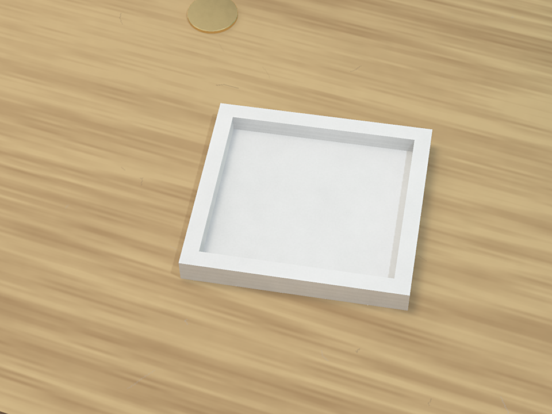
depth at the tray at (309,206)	546 millimeters
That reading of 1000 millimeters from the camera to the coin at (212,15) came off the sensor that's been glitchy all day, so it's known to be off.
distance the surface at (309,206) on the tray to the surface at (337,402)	90 millimeters
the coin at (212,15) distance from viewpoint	612 millimeters
